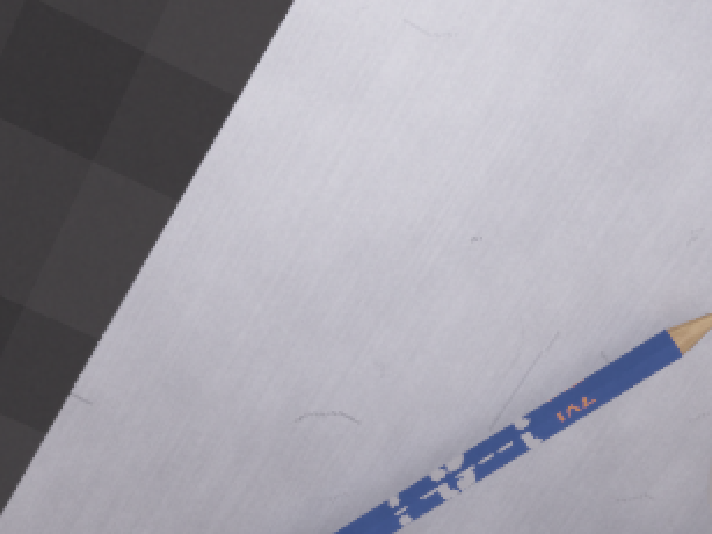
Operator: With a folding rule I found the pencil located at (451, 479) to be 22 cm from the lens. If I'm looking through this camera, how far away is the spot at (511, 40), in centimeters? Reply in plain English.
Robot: It's 20.3 cm away.
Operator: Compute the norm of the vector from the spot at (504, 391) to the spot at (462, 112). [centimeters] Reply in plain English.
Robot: Straight line: 4.7 cm.
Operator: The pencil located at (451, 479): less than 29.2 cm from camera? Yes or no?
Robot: yes
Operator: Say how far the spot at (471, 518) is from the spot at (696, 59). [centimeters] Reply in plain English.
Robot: I get 8.4 cm.
